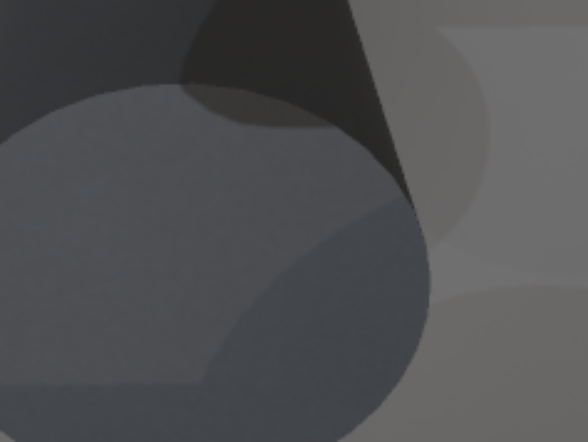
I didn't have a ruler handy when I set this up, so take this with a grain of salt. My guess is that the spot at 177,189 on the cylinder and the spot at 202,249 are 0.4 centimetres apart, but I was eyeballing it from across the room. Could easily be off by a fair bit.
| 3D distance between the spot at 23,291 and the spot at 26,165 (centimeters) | 1.2 |
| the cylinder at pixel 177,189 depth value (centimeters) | 9.5 |
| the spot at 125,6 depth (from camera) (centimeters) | 10.2 |
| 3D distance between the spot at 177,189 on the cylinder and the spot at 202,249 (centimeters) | 0.6 |
